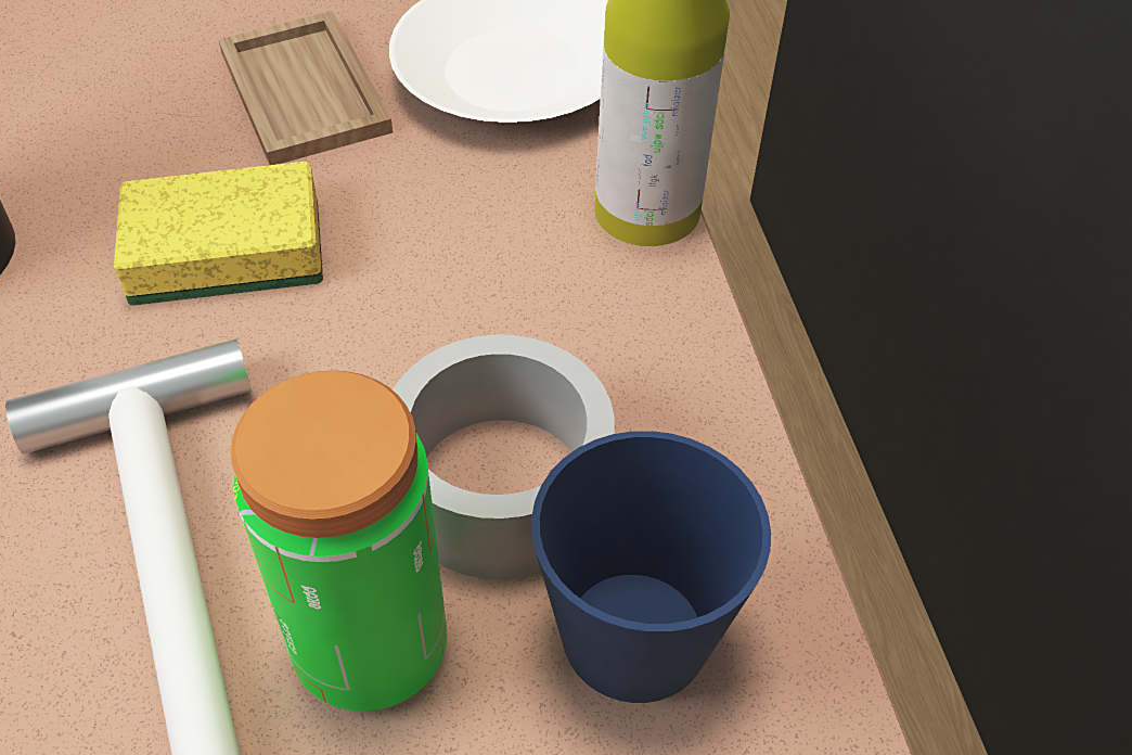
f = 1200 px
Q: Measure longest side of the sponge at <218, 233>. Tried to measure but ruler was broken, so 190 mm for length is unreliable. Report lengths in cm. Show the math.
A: Distance ≈ 61.8 cm
Edge pixels: (116, 244), (317, 222)
Size in pixels = √((317 − 116)² + (244 − 222)²) = 202 px
True size = distance × size in pixels / focal length = 61.8 × 202 / 1200 = 10.4 cm
